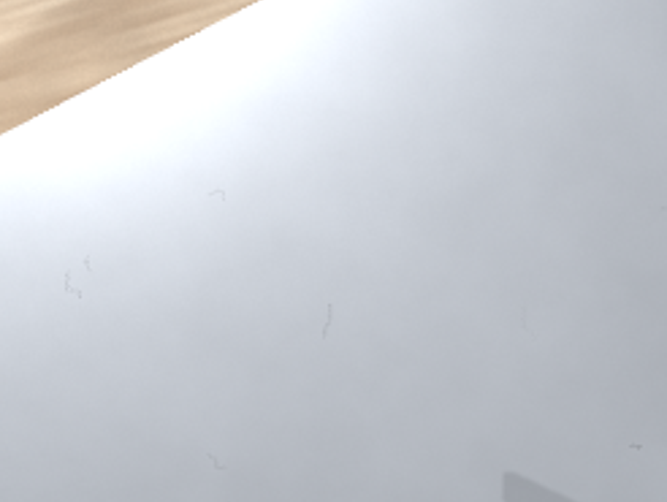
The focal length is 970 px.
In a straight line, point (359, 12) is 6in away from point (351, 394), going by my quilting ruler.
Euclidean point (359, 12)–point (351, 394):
6in.
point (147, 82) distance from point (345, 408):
6in.
